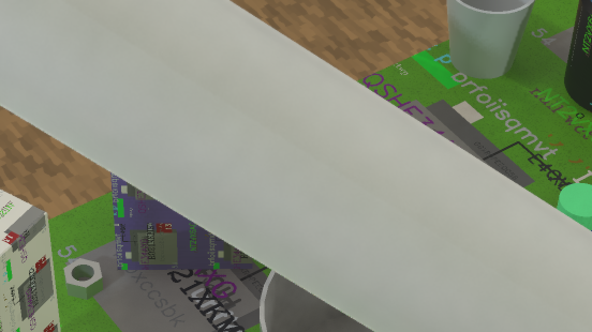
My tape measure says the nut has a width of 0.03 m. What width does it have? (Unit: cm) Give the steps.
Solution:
True span ≈ 3.0 cm (your figure)
There's nothing to calculate: the width is 3.0 cm.
